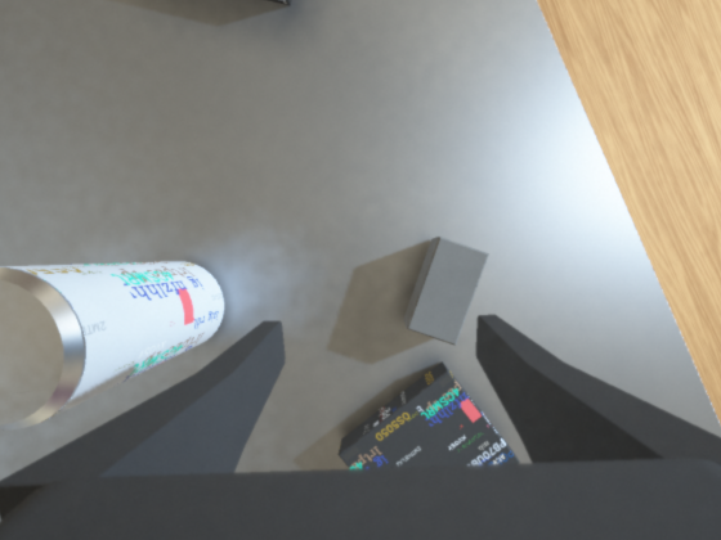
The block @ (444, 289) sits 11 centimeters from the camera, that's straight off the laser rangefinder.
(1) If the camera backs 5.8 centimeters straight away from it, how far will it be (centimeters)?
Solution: 16.8 centimeters
